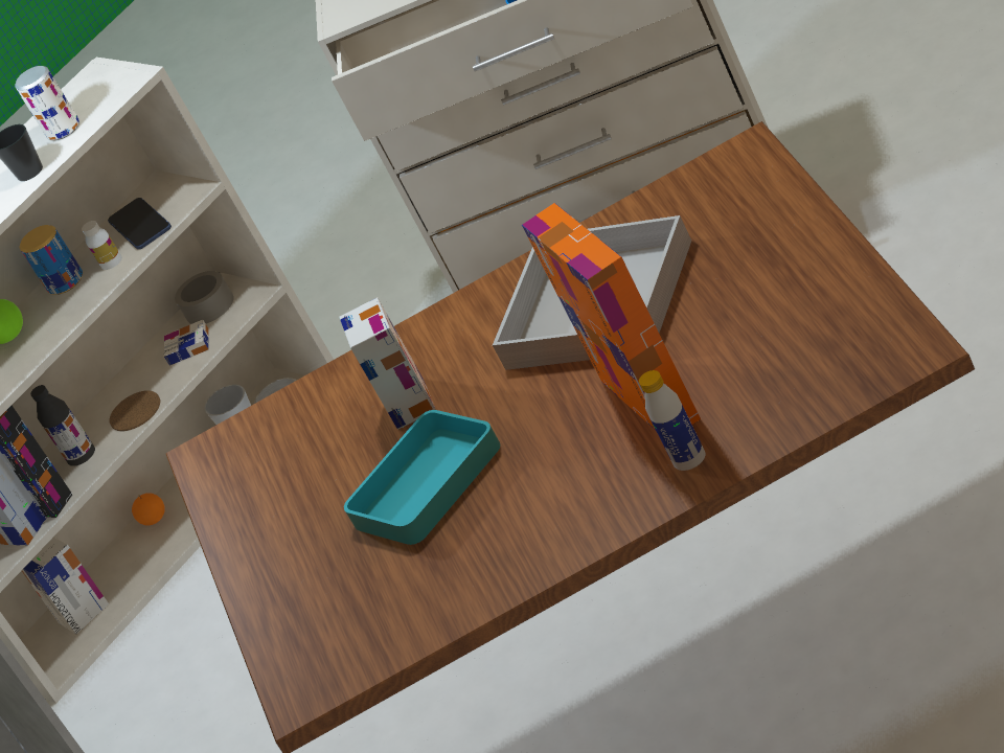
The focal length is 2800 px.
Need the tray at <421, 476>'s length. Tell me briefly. About 0.7 feet.
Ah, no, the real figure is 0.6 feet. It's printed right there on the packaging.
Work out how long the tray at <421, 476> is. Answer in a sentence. It's 0.6 feet long.
